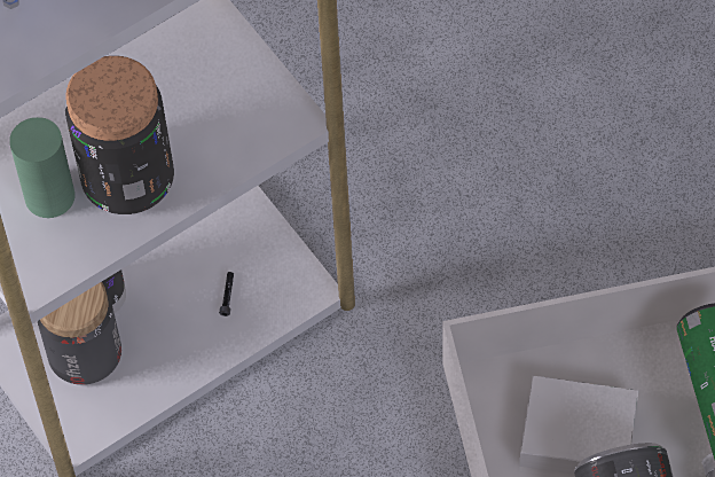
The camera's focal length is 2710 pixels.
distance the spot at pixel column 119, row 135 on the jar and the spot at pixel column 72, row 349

0.31 m

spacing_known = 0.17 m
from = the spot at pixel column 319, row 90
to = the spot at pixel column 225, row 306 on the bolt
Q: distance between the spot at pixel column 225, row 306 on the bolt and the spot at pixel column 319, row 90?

0.17 m

